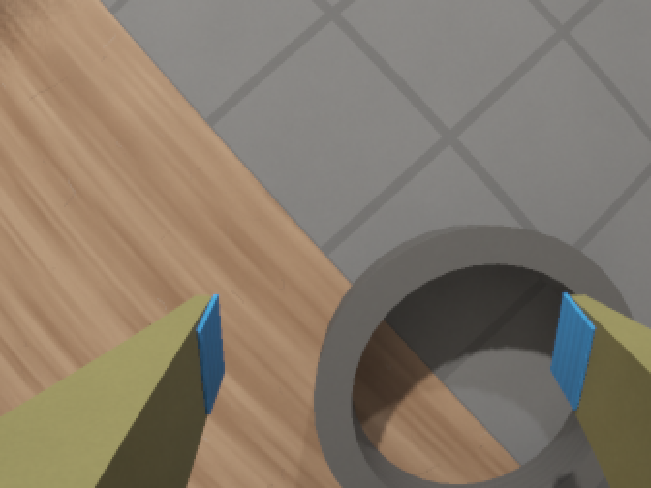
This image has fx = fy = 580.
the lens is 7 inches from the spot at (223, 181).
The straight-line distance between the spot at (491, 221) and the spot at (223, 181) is 3.3 inches.
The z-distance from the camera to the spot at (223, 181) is 7 inches.
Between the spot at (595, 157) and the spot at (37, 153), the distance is 7.3 inches.
